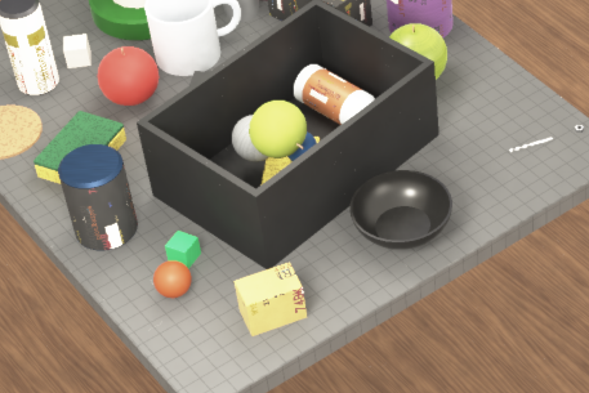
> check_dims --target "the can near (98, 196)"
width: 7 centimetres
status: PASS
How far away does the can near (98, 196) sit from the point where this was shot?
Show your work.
Real span = 7.0 cm (given)
Edge pixels: (67, 204), (130, 189)
Span in the image = √((130 - 67)² + (204 - 189)²) = 65 px
Focal length ≈ 1730 px
Depth = focal length · real span / span in the image = 1730 · 7.0 / 65 = 186.3 cm
